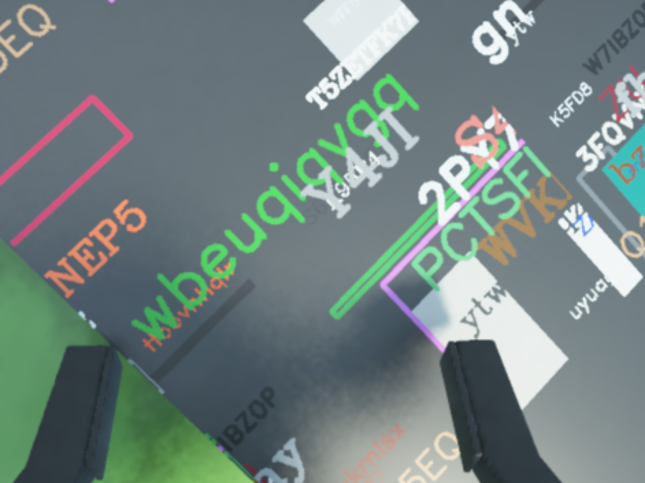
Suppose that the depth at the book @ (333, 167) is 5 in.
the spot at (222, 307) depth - 5 in.
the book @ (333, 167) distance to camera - 5 in.
